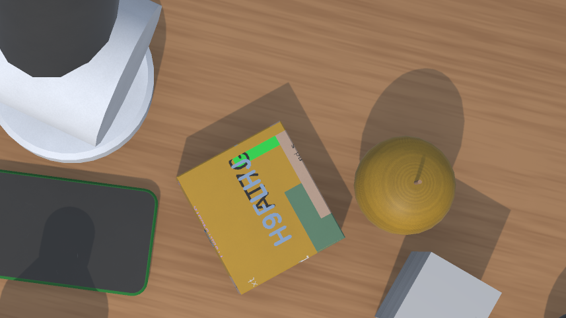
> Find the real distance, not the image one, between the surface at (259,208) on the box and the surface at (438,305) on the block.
My estimate is 129 mm.
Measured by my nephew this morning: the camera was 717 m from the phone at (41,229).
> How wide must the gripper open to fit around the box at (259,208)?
79 mm
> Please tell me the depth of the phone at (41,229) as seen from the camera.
It looks closer to 717 mm, so I'd double-check that 717 m.
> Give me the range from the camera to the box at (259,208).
It's roughly 699 mm from the lens.
